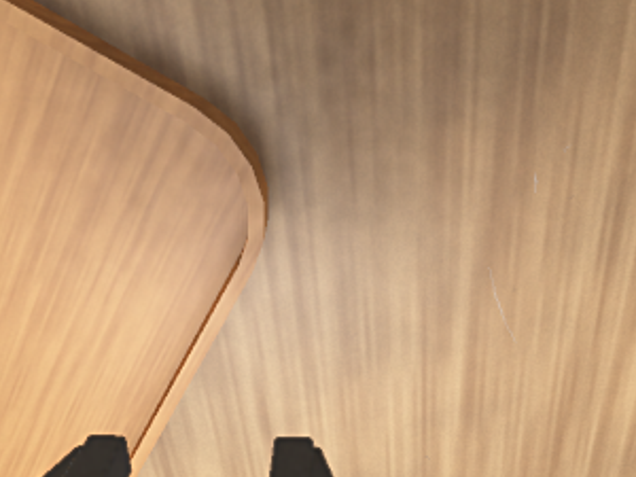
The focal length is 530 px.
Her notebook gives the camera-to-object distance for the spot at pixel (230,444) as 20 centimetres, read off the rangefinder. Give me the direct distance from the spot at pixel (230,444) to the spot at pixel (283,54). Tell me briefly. Straight line: 14.1 centimetres.
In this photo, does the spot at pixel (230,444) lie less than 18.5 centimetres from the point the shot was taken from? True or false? False.
